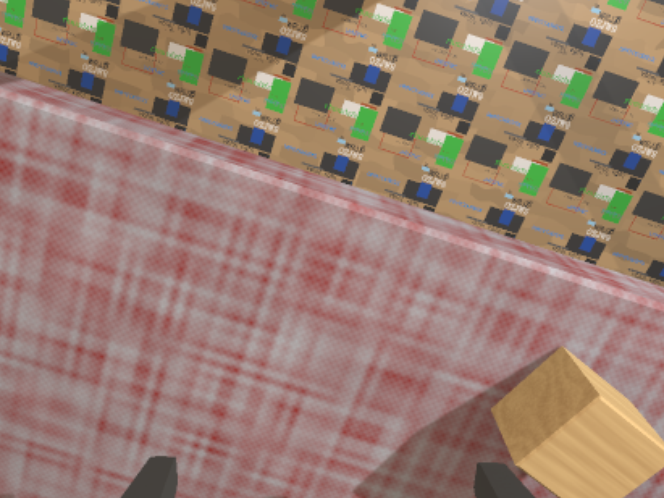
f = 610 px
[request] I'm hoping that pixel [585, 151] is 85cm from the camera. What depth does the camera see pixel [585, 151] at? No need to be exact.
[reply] Looks like 111cm.
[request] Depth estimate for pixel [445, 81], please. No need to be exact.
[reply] I'd say 107cm.
